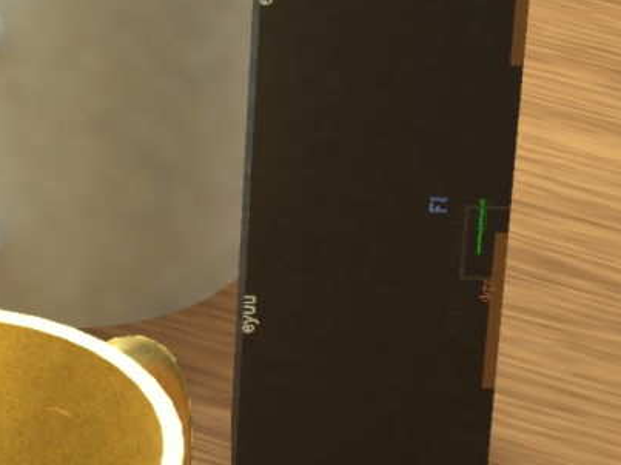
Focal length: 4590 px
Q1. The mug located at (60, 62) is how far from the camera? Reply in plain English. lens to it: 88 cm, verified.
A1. The range from the camera to the mug located at (60, 62) is 88 cm.

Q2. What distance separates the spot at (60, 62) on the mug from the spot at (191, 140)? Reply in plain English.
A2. Measured in 3D, the distance from the spot at (60, 62) on the mug to the spot at (191, 140) is 3.5 cm.

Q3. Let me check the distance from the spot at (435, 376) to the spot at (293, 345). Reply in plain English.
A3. The 3D distance between the spot at (435, 376) and the spot at (293, 345) comes to 2.7 cm.

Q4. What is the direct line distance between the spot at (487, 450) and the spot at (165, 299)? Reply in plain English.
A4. The Euclidean distance from the spot at (487, 450) to the spot at (165, 299) measures 9.9 cm.

